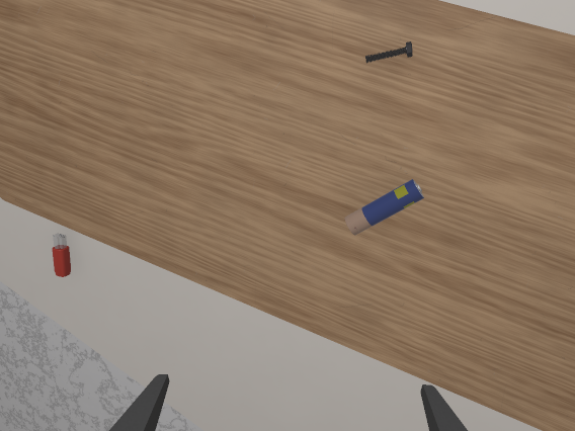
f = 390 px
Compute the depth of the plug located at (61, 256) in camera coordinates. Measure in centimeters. 43.6 centimetres
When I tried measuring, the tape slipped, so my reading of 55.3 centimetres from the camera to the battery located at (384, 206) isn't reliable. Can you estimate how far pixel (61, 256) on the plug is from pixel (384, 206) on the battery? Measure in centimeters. 36 centimetres
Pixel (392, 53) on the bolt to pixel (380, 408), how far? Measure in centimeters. 33.3 centimetres
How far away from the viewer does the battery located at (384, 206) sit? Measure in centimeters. 31.5 centimetres
